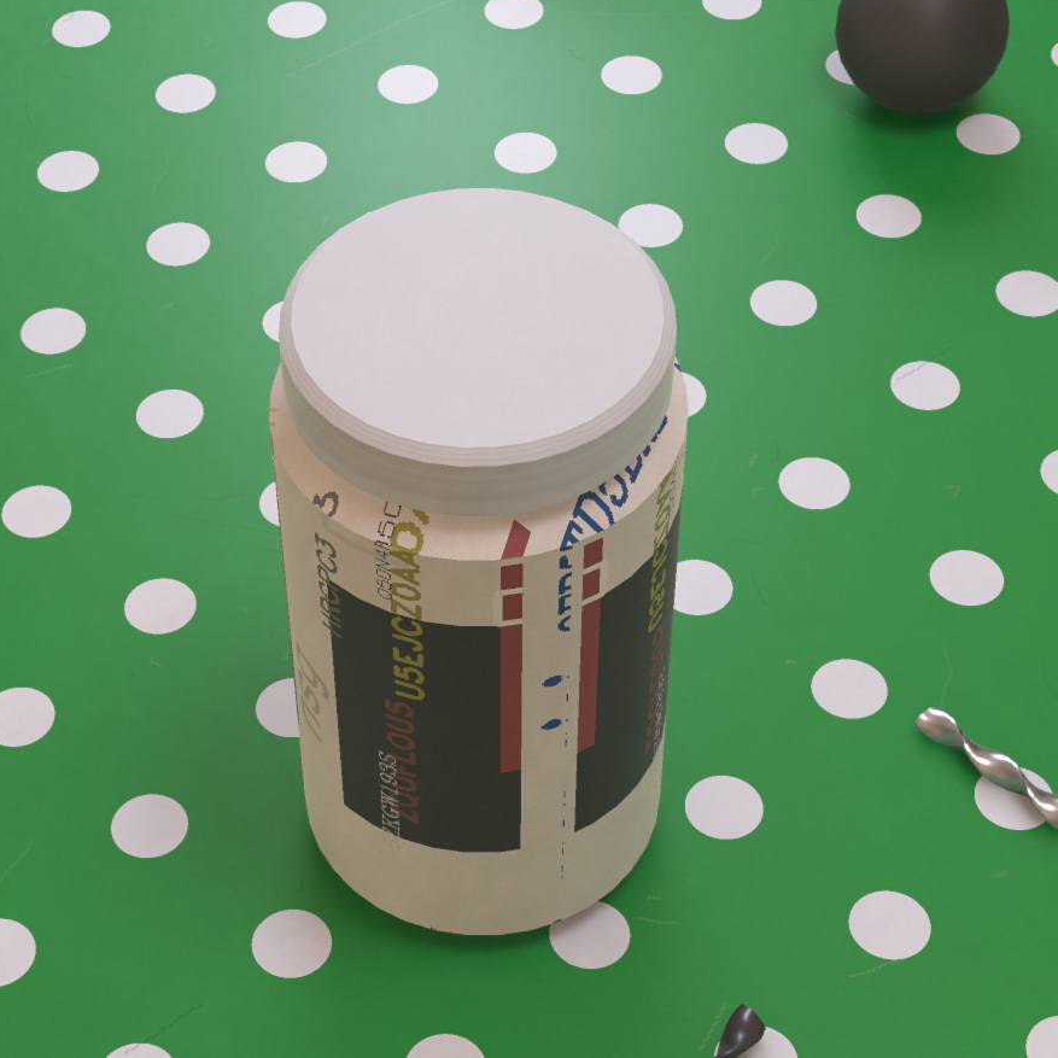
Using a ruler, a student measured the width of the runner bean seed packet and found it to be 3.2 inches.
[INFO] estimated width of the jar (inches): 2.5
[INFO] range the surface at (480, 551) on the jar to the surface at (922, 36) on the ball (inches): 10.1
